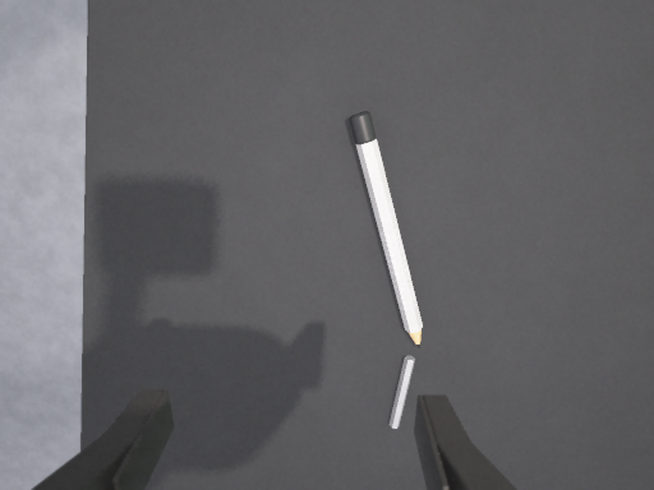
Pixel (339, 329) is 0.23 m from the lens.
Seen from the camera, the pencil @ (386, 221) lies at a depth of 0.195 m.
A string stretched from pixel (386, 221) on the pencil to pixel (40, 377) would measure 1.564 m.
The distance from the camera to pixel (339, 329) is 0.23 m.
